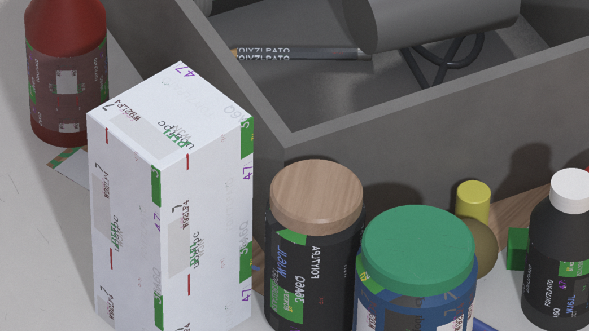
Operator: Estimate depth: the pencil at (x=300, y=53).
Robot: ~7ft
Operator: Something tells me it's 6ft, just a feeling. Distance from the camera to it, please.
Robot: ~7ft
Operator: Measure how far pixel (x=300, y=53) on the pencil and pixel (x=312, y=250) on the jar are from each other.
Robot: ~1ft
